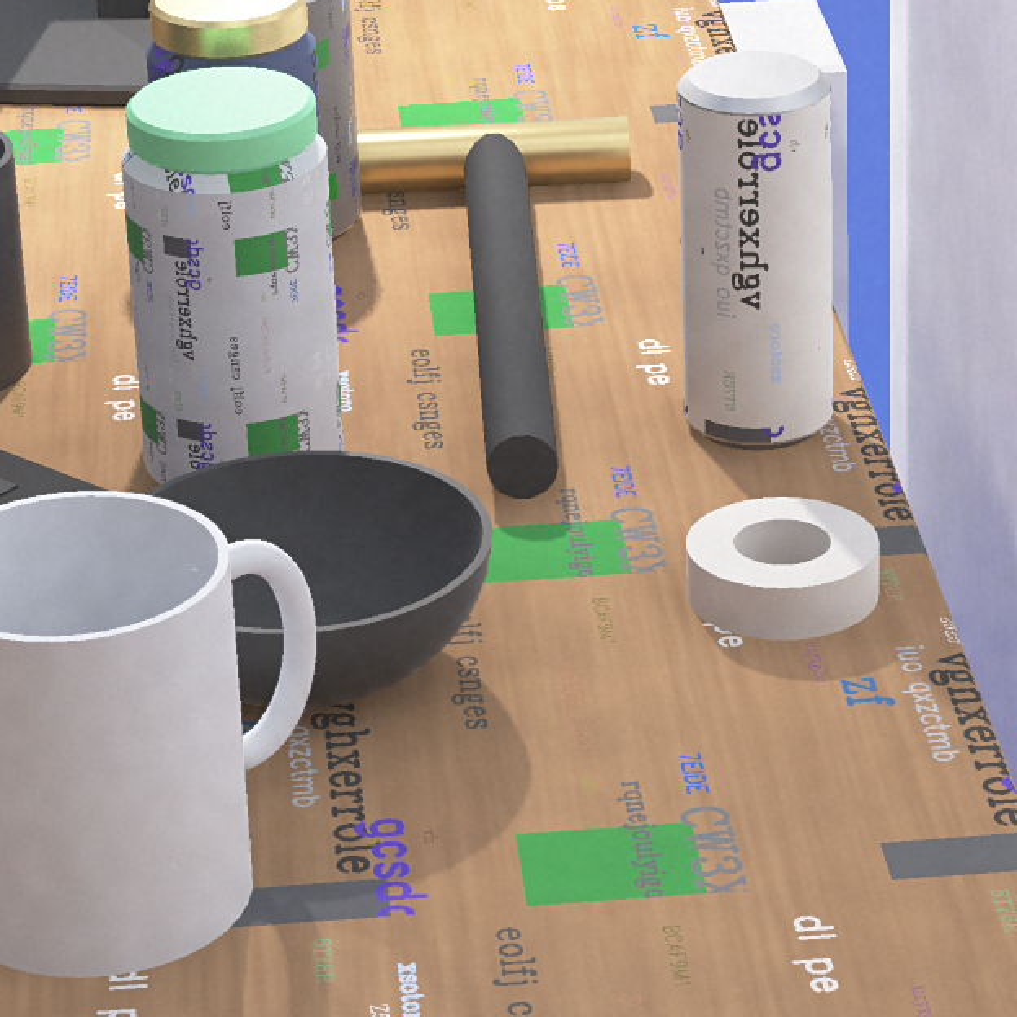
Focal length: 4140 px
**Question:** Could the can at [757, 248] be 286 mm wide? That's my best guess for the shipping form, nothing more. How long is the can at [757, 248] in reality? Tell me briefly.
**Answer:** The span of the can at [757, 248] along its longest direction is 140 mm.

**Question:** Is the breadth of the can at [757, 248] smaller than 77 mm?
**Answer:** Yes

